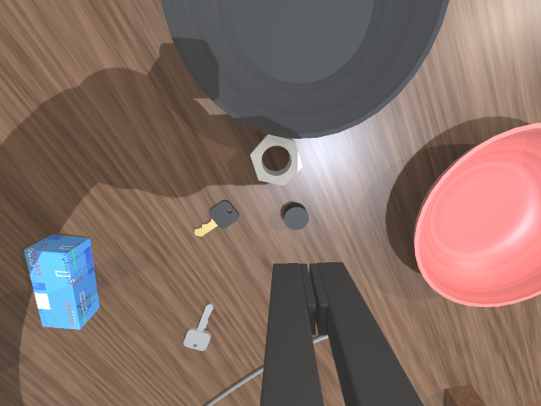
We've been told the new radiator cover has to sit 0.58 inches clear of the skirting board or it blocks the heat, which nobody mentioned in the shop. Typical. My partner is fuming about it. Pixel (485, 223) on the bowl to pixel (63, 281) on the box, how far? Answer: 13.3 inches
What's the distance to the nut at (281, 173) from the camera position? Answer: 6.8 inches
